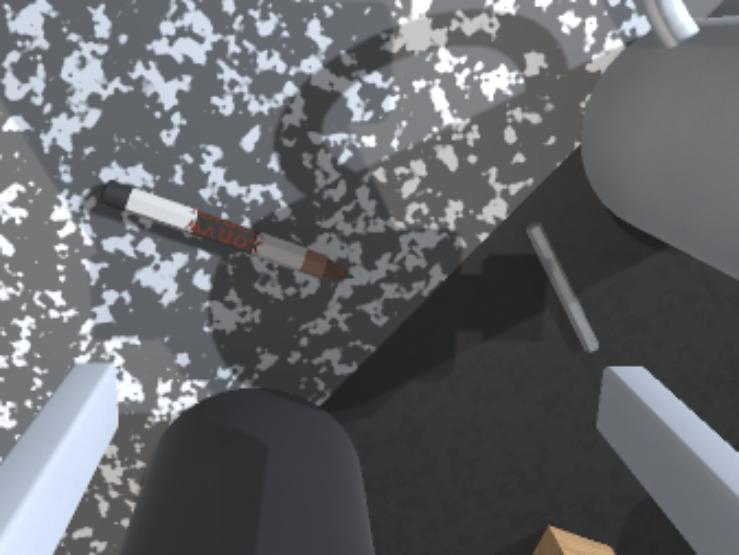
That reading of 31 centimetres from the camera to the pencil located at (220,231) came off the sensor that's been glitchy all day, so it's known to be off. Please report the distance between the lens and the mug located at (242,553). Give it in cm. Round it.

18 centimetres.

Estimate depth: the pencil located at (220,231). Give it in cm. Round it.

24 centimetres.

